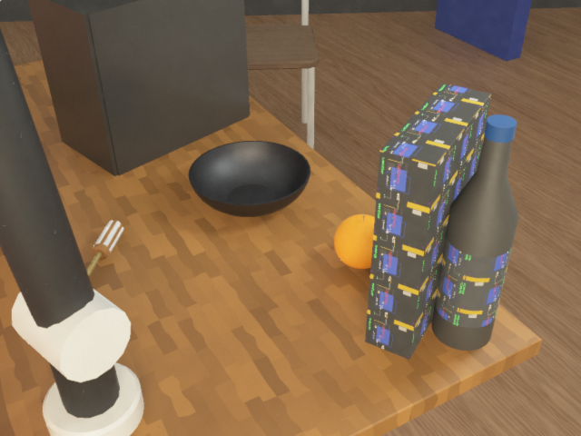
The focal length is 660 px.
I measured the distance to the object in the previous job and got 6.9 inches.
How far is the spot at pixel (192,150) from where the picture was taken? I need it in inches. 49.2 inches.
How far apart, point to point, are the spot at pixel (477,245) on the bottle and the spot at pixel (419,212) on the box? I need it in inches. 3.6 inches.
